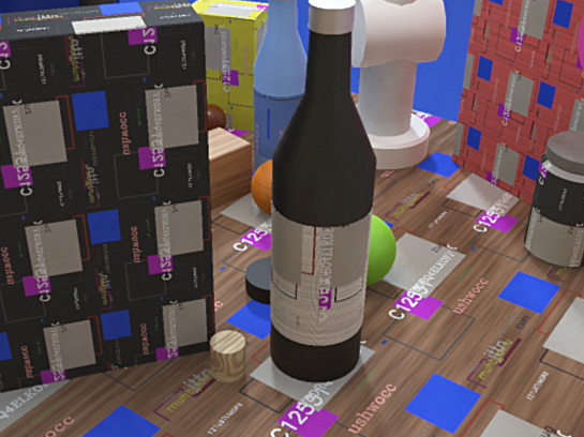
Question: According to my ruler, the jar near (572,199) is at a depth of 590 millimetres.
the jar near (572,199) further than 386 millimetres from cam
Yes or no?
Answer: yes

